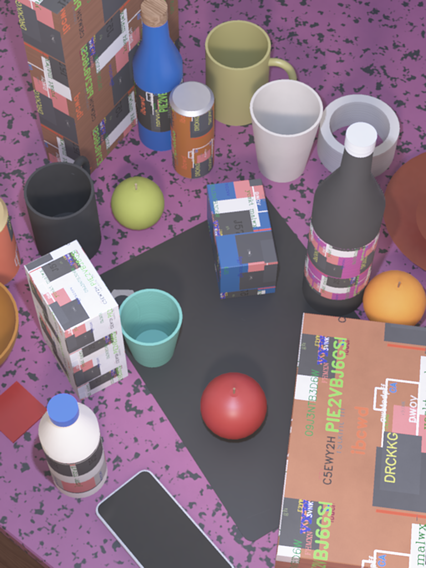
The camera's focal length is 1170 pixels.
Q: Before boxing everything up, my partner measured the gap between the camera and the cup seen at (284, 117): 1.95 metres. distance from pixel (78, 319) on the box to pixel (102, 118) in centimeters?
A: 45.3 centimetres
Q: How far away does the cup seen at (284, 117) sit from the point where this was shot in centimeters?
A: 195 centimetres
